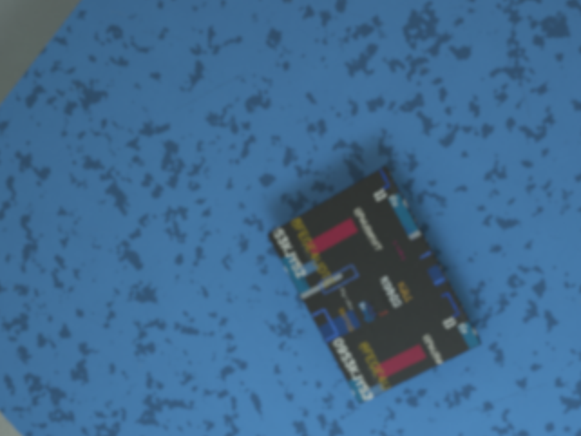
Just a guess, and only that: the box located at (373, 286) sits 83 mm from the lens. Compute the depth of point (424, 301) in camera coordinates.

315 mm

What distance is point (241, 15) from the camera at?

381 mm

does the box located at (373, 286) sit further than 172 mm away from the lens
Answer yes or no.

yes

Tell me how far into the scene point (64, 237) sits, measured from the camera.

420 mm

